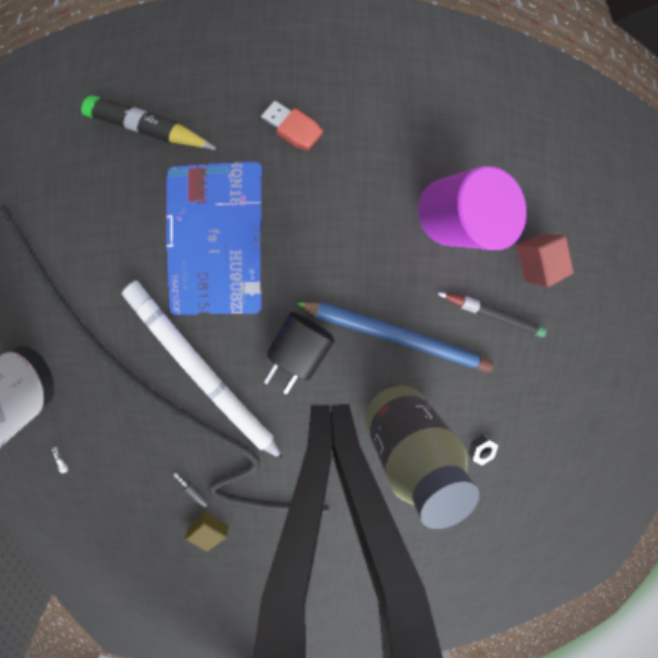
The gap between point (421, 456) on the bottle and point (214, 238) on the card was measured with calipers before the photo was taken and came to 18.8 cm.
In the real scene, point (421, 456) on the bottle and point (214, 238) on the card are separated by 18.8 cm, point to point.
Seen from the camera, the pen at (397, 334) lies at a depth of 23.9 cm.
